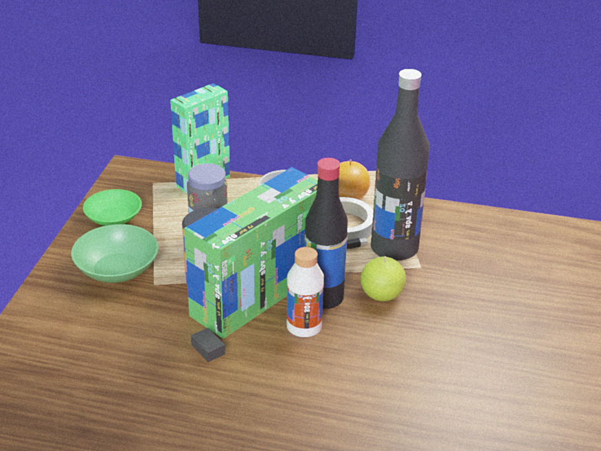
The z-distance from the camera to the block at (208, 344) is 1.37 metres.
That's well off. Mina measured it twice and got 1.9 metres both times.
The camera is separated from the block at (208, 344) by 1.9 metres.
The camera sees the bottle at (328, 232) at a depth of 1.92 metres.
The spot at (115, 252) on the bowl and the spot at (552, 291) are 0.93 metres apart.
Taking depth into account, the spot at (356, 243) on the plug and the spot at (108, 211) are 0.57 metres apart.
